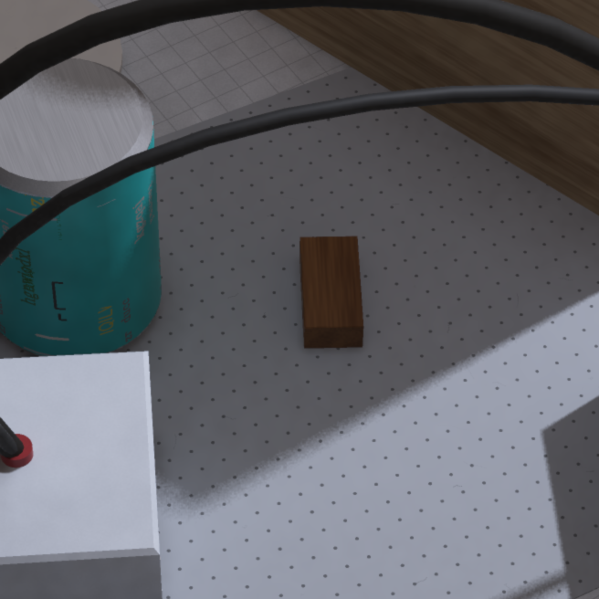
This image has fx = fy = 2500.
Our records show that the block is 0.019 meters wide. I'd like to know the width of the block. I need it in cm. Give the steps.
Physical size = 1.9 cm (as stated)
There's nothing to calculate: the width is 1.9 cm.
